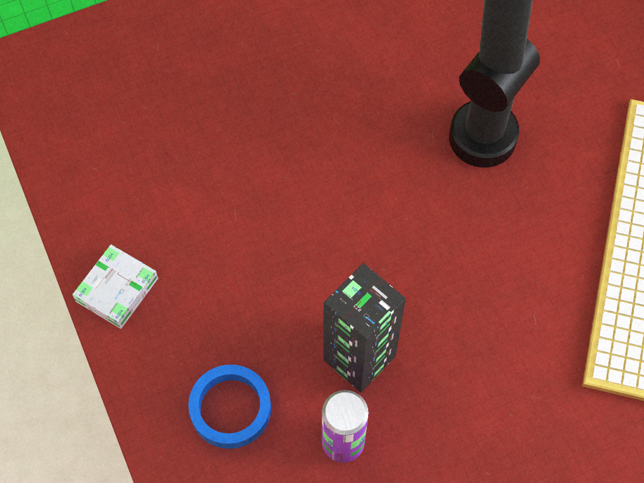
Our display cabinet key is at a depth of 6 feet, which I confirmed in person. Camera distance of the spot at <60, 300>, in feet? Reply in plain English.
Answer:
Measured from the camera, the spot at <60, 300> is 7.7 feet away.
